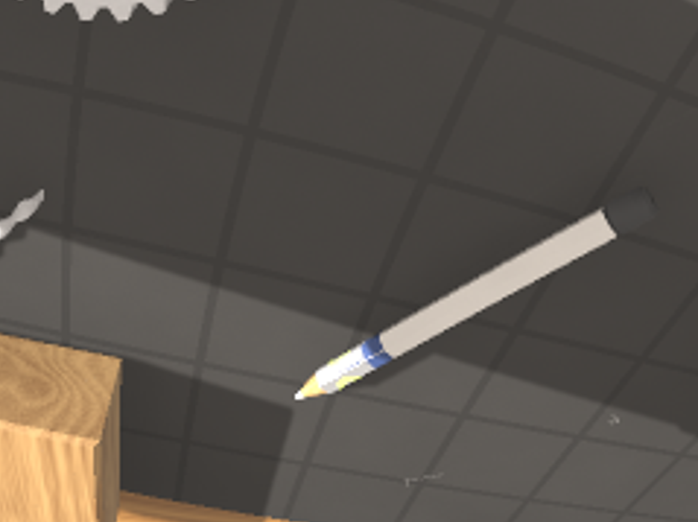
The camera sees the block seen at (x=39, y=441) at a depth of 7 in.
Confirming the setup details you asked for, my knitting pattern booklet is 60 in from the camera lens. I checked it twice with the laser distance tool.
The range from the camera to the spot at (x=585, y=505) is 10 in.
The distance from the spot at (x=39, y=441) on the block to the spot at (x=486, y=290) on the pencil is 4 in.
